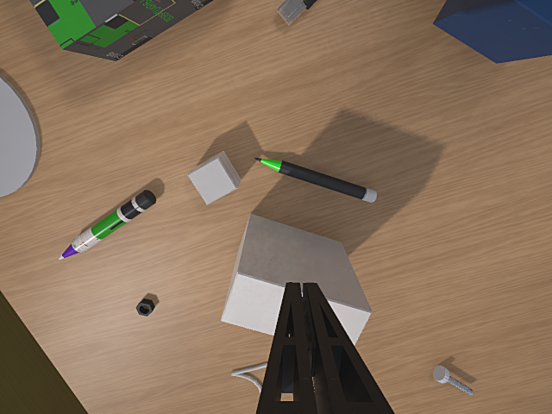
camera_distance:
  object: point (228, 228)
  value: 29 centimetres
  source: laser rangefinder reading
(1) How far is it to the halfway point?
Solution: 14.5 centimetres
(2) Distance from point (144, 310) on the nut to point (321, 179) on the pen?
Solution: ~21.4 centimetres
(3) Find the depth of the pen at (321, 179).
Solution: ~26.4 centimetres
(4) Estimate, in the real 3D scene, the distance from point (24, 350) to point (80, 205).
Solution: ~46 centimetres
